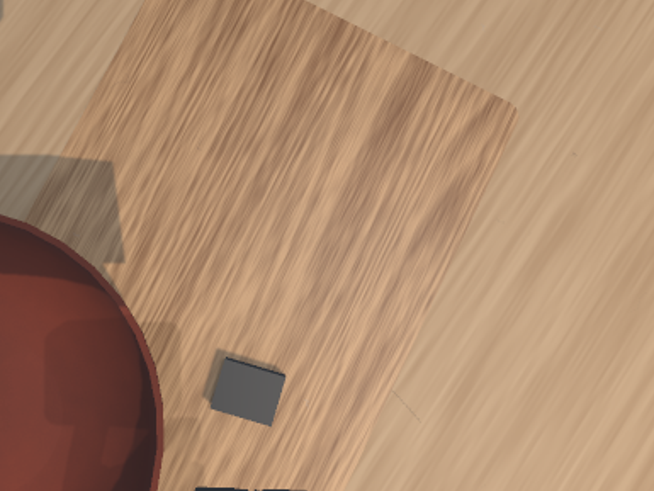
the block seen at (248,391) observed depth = 322 millimeters.
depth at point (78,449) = 318 millimeters.
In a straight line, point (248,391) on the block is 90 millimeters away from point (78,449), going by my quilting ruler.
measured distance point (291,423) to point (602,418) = 166 millimeters.
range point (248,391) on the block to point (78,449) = 90 millimeters.
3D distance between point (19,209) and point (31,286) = 45 millimeters.
